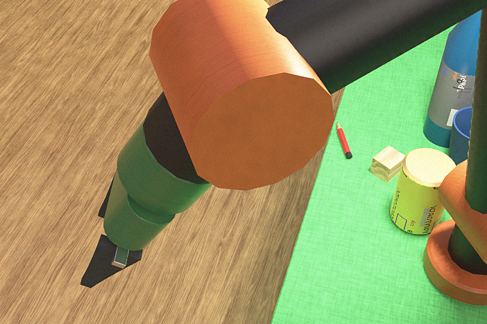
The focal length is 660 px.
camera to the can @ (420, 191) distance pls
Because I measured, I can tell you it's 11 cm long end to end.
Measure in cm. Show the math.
Actual size ≈ 11.0 cm, as given
Opposite edges: (411, 233), (432, 149)
Size in pixels = √((432 - 411)² + (233 - 149)²) = 87 px
Depth = focal length · actual size / size in pixels = 660 · 11.0 / 87 = 83.4 cm
